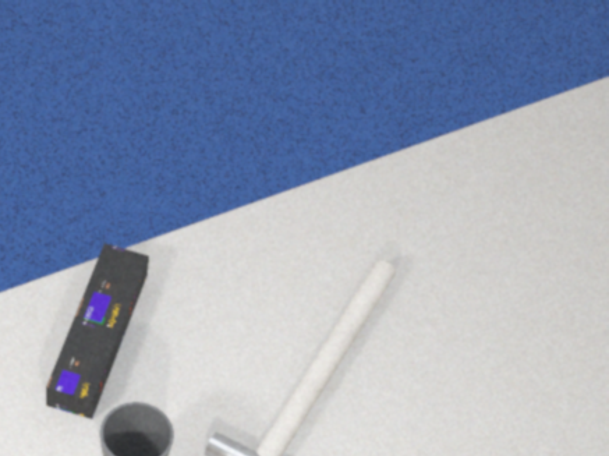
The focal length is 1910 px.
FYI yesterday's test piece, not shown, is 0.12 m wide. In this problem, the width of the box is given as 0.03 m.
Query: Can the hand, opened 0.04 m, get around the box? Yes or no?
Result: yes
